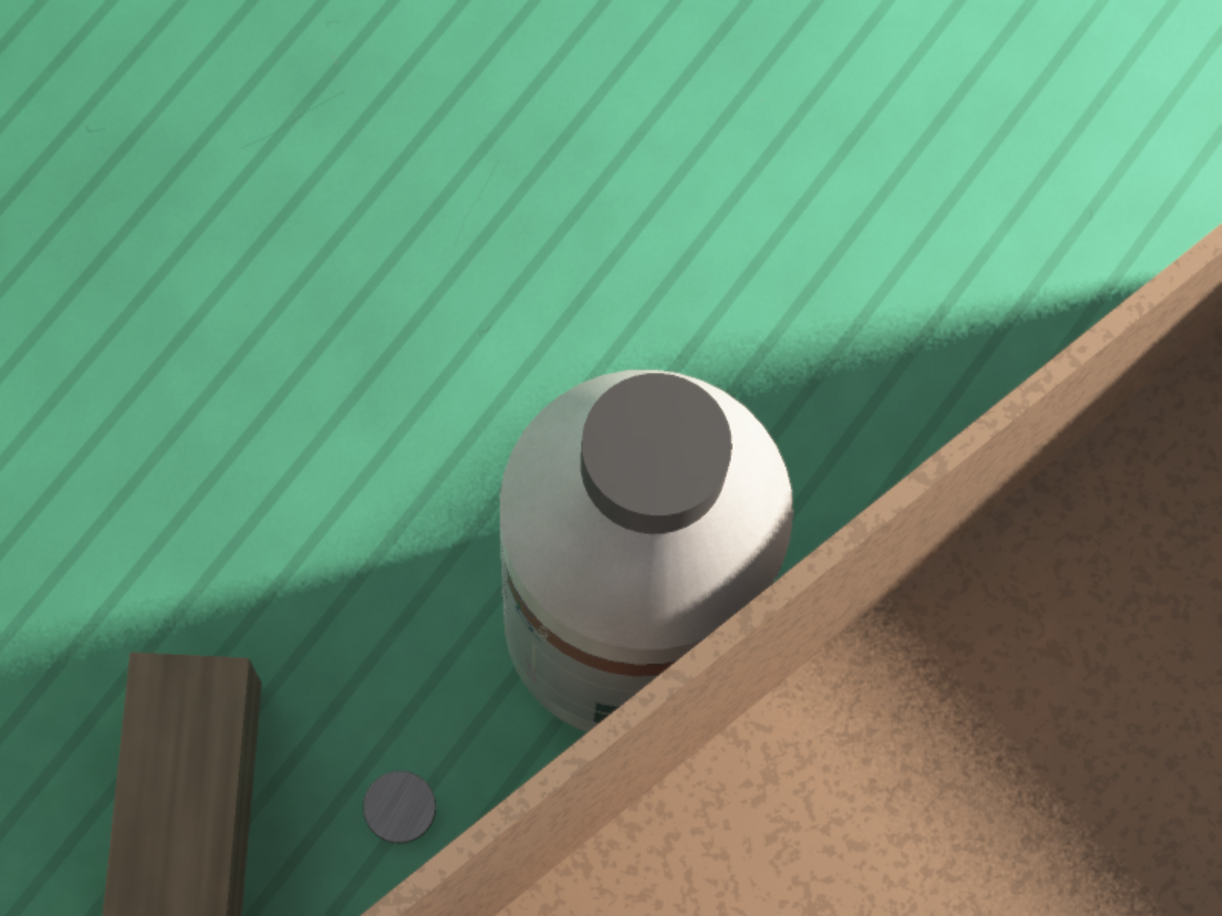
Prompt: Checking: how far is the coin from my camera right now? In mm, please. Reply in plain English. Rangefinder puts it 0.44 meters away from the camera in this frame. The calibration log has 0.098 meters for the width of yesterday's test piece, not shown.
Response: The camera is separated from the coin by 440mm.

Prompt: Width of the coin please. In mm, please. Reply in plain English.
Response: Measured across, the coin comes to 14mm.

